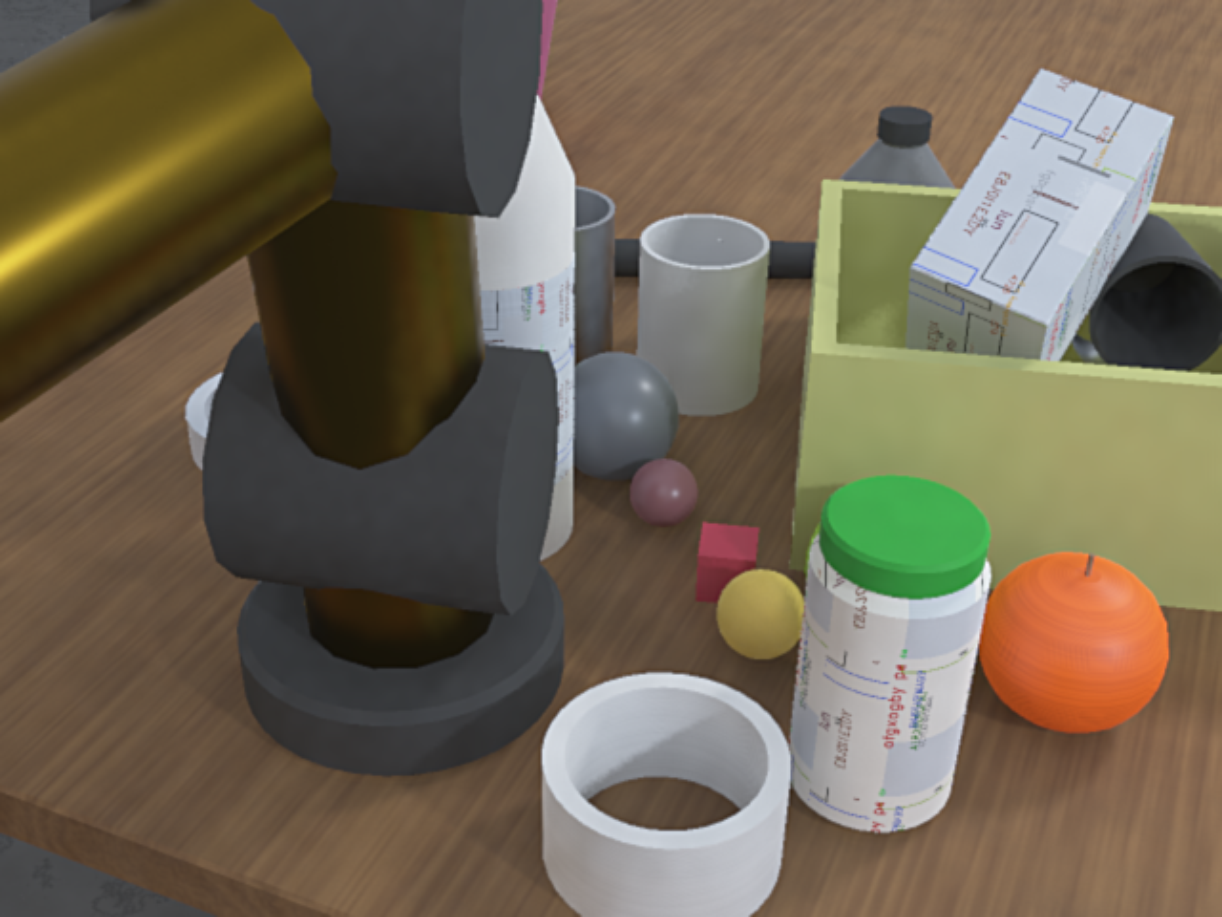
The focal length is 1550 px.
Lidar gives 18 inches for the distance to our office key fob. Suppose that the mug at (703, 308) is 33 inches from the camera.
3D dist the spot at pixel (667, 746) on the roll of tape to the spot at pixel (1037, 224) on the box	11 inches
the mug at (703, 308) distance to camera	33 inches
